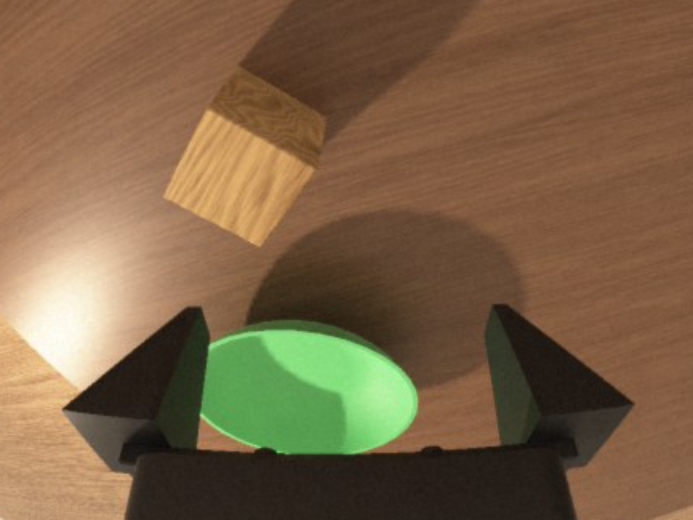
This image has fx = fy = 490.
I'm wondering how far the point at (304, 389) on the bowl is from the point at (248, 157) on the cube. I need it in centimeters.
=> 20.7 cm.
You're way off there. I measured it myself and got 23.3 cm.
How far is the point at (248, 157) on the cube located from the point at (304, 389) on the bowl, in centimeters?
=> 23.3 cm.
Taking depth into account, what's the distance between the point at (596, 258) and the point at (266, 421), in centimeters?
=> 27.6 cm.
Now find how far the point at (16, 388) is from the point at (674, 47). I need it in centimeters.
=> 236.1 cm.
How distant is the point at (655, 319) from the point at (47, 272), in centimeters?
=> 45 cm.
